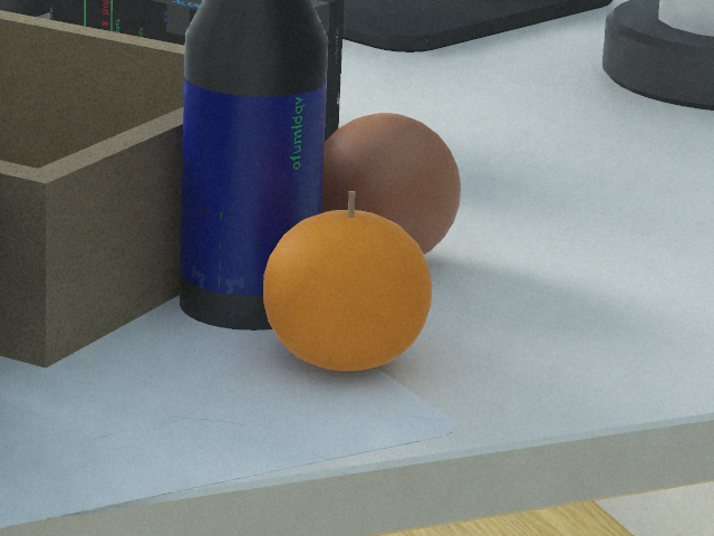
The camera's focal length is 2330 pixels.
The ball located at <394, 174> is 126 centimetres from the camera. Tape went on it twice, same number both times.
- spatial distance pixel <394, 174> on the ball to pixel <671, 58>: 43 centimetres
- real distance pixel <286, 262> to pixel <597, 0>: 82 centimetres
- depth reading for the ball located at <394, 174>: 126 centimetres
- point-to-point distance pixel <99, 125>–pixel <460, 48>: 45 centimetres
